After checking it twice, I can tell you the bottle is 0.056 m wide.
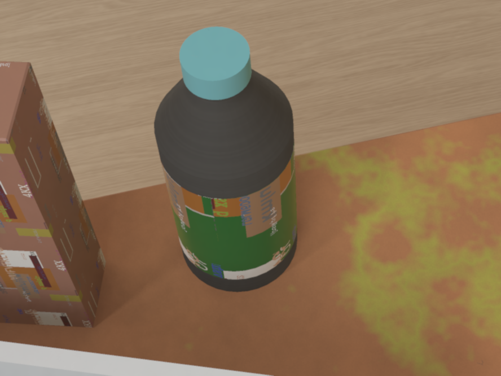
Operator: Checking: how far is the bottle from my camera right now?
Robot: 0.385 m
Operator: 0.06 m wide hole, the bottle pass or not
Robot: Yes
